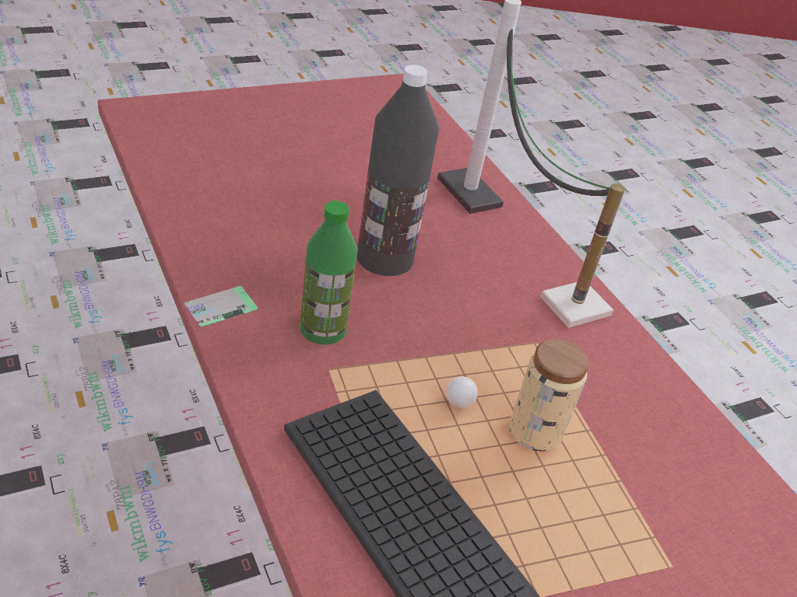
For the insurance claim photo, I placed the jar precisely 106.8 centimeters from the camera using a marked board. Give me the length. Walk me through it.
Distance from the camera = 106.8 cm (from the question)
Edge pixels: (531, 448), (567, 341)
Size in pixels = √((567 - 531)² + (448 - 341)²) = 113 px
Focal length ≈ 890 px
Actual size = distance from the camera × size in pixels / focal length = 106.8 × 113 / 890 = 13.6 cm
